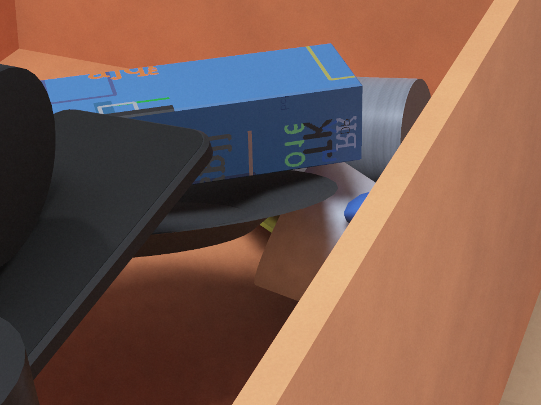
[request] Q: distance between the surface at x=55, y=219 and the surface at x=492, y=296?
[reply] about 164 mm
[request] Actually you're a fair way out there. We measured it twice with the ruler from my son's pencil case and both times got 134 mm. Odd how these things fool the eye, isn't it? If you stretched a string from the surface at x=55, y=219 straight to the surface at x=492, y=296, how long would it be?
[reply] 134 mm
